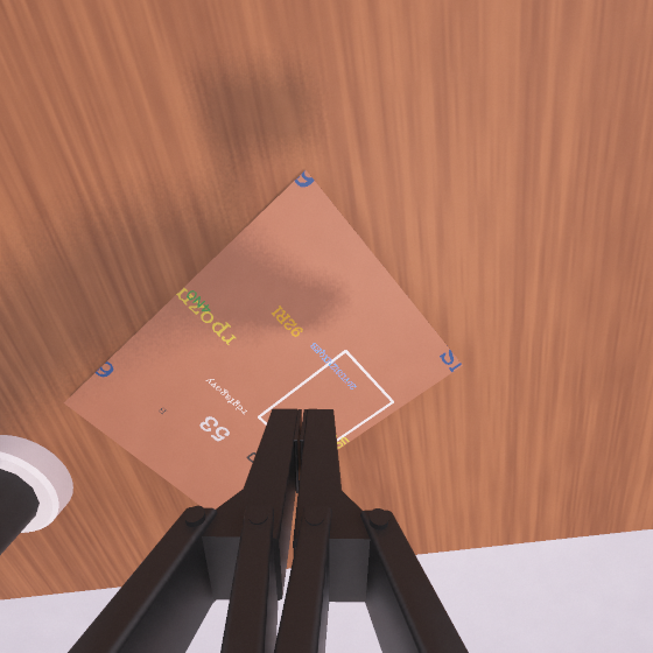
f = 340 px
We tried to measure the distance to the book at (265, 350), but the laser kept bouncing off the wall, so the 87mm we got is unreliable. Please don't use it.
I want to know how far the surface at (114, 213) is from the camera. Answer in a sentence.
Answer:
The surface at (114, 213) sits 216mm from the camera.
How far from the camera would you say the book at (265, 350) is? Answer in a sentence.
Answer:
Measured from the camera, the book at (265, 350) is 239mm away.
